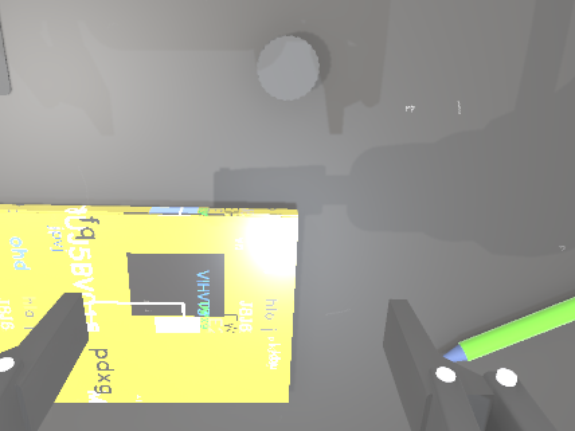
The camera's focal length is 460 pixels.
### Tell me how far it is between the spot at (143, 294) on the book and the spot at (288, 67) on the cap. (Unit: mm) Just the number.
143

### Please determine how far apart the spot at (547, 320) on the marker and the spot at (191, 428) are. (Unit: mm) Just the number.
227

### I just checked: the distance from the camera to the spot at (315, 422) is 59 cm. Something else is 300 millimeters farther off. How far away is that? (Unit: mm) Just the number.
890

